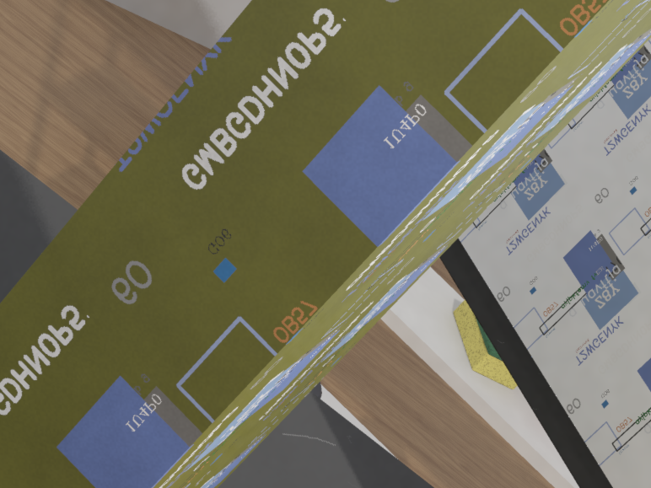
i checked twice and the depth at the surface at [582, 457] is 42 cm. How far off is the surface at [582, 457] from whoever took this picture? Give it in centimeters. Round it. 42 cm.
